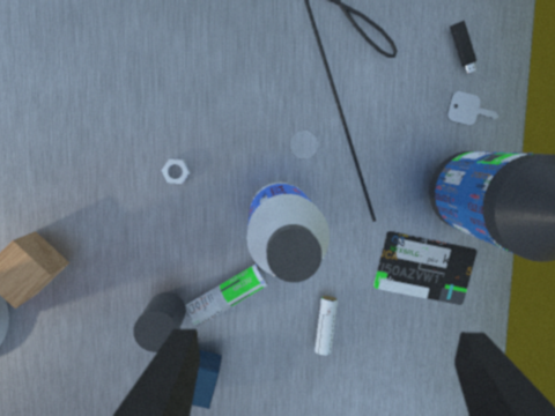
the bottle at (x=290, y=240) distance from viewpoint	26 centimeters.
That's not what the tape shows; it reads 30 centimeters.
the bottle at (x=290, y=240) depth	30 centimeters.
